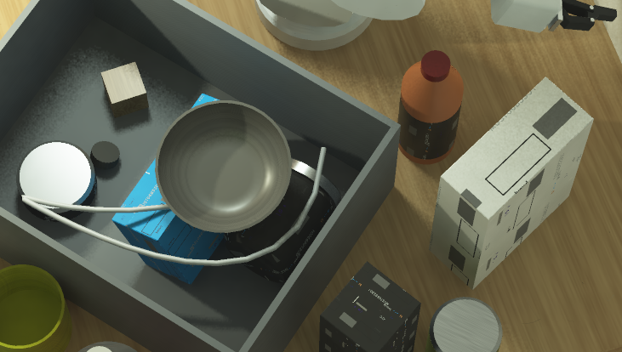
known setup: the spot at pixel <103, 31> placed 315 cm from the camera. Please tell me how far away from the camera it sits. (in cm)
It's 315 cm.
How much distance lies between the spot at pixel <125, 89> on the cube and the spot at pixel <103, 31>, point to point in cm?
I get 14 cm.
